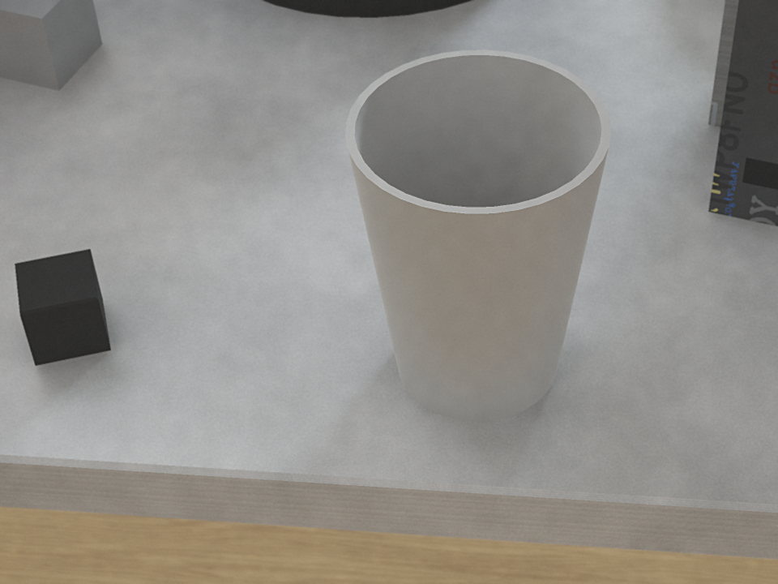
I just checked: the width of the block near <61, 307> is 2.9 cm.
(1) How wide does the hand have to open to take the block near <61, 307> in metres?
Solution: 0.029 m wide.
